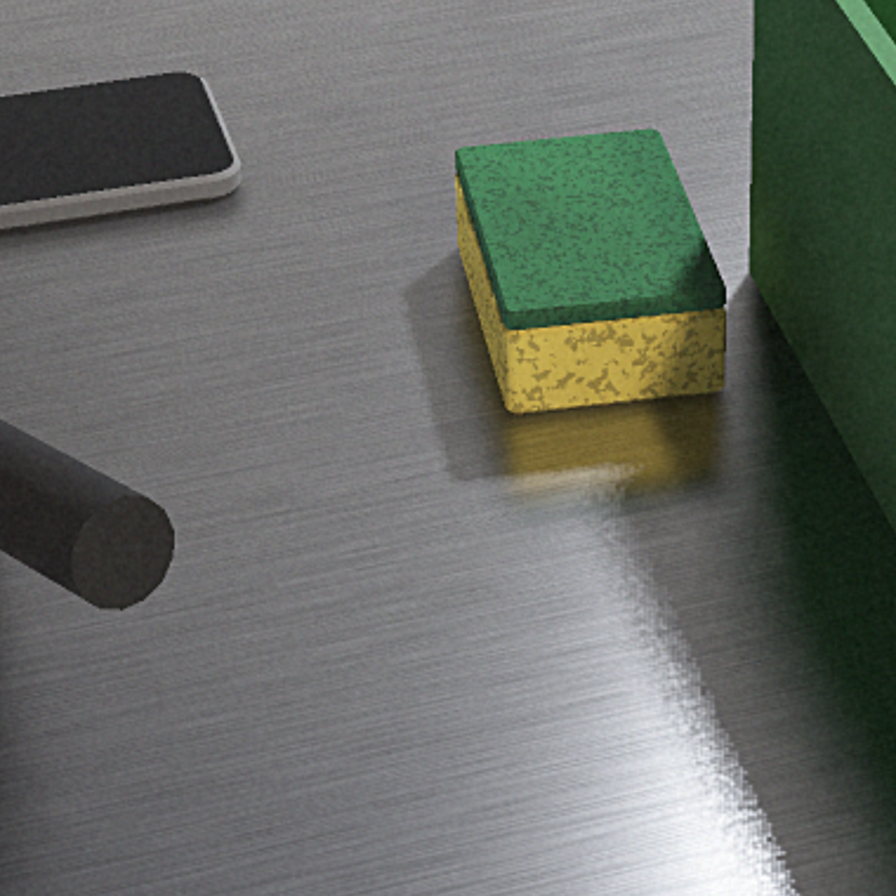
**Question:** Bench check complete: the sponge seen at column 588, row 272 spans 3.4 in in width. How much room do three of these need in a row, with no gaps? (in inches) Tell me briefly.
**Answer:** Going by the figure you gave, it's 10.2 in.

